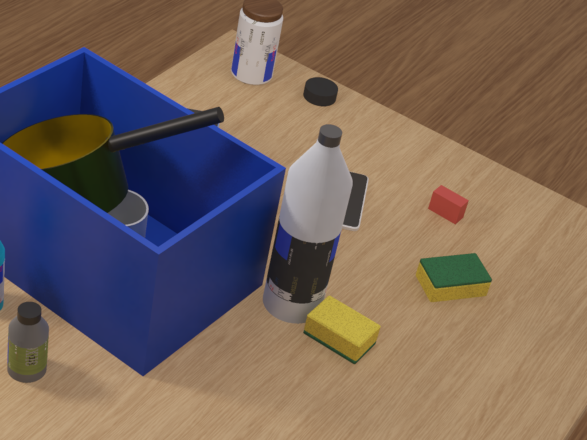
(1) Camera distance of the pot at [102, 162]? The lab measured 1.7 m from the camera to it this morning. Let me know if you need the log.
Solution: 1.7 m
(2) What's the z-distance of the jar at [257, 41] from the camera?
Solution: 2.15 m
